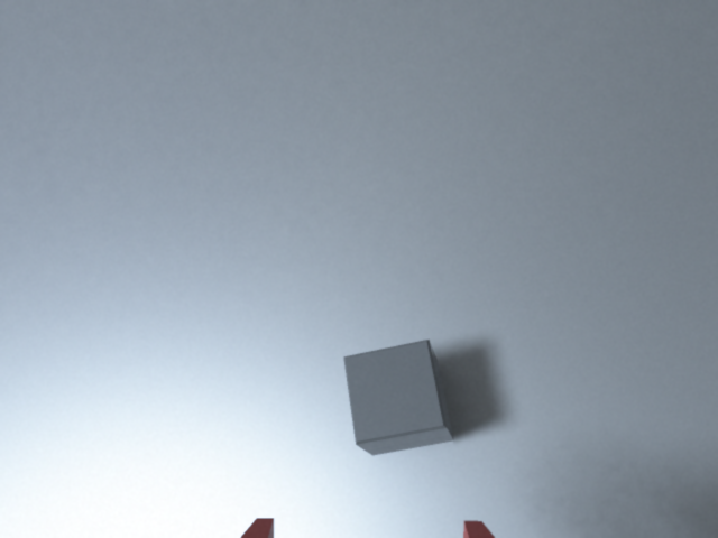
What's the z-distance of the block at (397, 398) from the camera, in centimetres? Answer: 24.6 centimetres
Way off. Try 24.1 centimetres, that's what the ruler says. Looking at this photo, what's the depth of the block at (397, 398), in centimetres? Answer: 24.1 centimetres
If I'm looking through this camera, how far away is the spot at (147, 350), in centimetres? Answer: 30.9 centimetres
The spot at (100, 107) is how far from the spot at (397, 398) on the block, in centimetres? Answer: 25.3 centimetres
